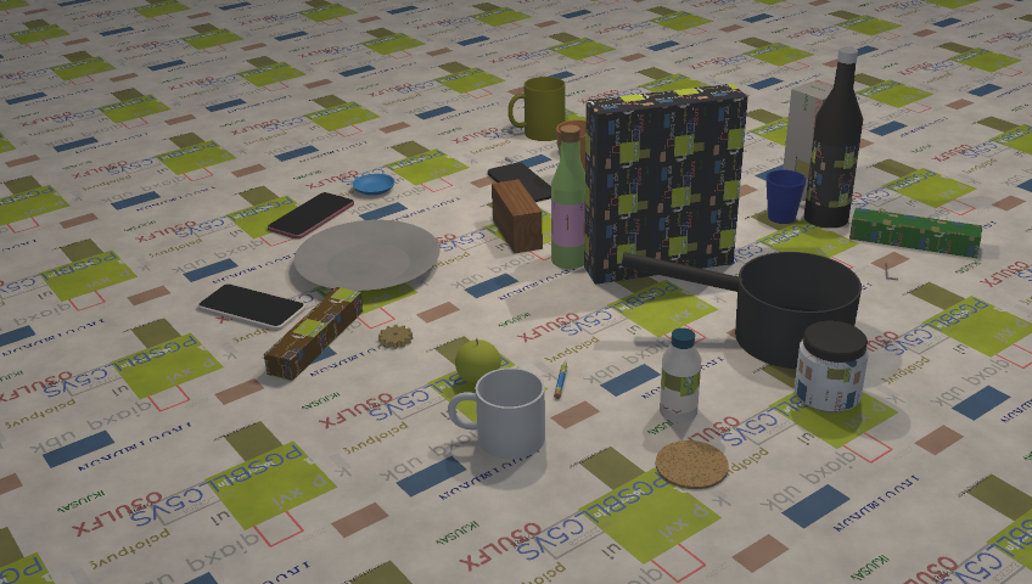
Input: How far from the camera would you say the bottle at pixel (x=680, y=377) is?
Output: 1.47 meters
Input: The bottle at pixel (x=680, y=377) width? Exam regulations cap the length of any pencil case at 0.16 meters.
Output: 0.05 meters
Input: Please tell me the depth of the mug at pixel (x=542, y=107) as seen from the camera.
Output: 2.26 meters
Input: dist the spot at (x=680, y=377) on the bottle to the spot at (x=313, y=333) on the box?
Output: 0.53 meters
